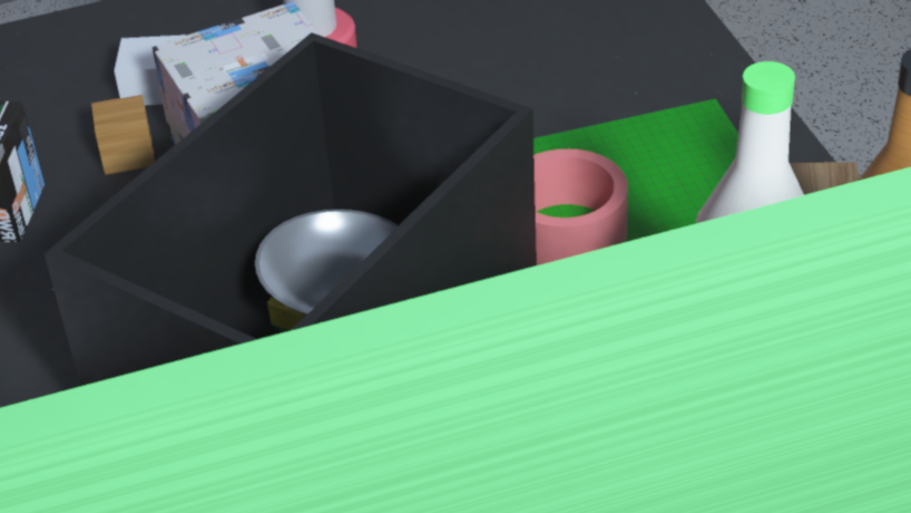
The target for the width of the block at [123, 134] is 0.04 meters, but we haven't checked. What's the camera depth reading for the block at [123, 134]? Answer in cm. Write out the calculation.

Physical size ≈ 4.4 cm
Endpoints: (96, 139), (148, 129)
Size in pixels = sqrt((148 - 96)^2 + (139 - 129)^2) = 53 px
Focal length ≈ 1810 px
Depth = focal length * physical size / size in pixels = 1810 * 4.4 / 53 = 150.3 cm
